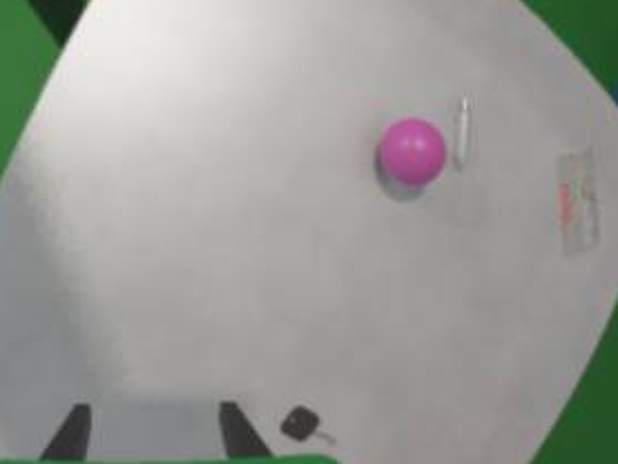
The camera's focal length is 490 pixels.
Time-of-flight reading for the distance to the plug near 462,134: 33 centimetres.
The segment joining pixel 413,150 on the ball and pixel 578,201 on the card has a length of 20.8 centimetres.
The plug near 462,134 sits 33 centimetres from the camera.
